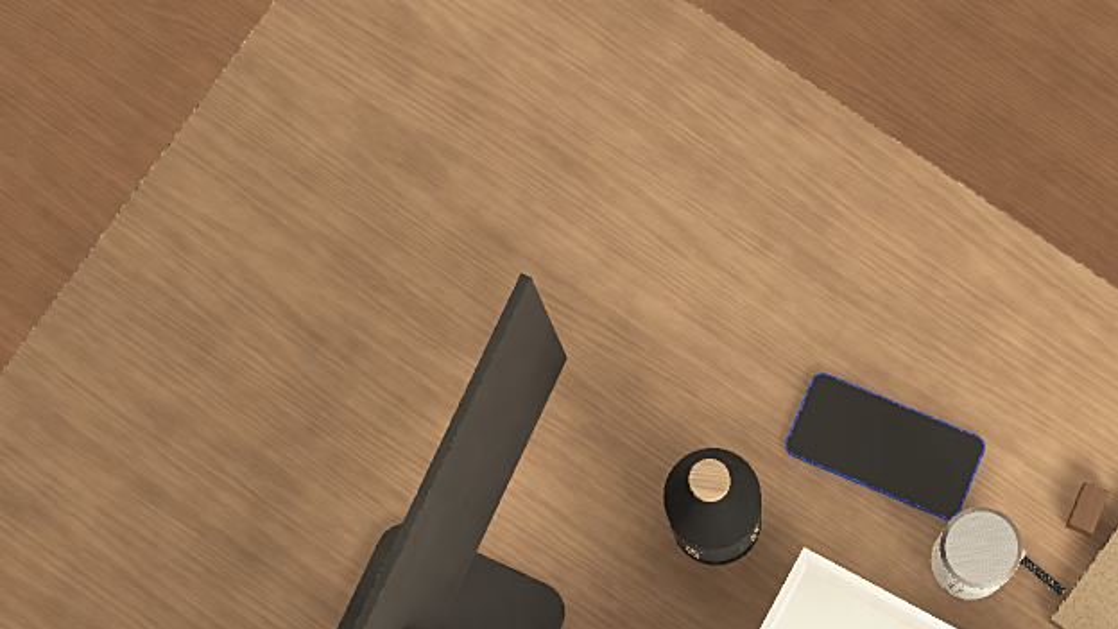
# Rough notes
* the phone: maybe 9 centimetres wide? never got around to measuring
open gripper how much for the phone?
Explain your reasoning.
Distance ≈ 227.8 cm
Edge pixels: (868, 486), (902, 405)
Span in pixels = √((902 - 868)² + (486 - 405)²) = 88 px
Focal length ≈ 2700 px
Actual span = distance · span in pixels / focal length = 227.8 · 88 / 2700 = 7.4 cm
